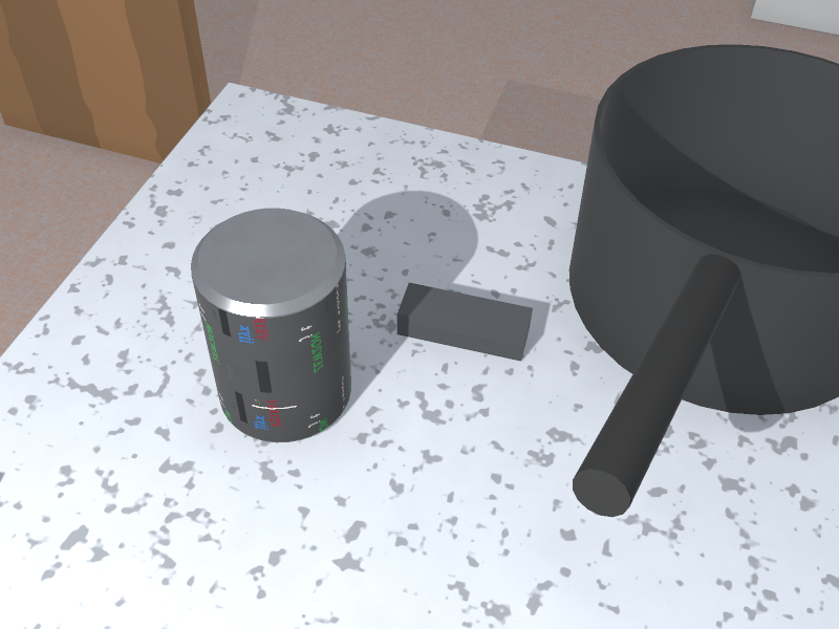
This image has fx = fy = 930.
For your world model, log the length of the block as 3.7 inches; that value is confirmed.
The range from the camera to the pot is 31.3 inches.
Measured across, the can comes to 3.4 inches.
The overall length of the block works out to 3.7 inches.
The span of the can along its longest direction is 6.1 inches.
